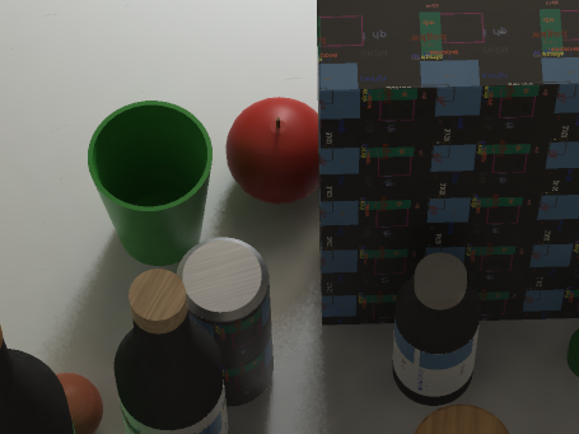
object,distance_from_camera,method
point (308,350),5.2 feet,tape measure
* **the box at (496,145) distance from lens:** 4.5 feet.
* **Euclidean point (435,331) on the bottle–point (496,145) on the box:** 0.5 feet.
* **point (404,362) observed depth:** 5 feet.
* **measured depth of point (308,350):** 5.2 feet.
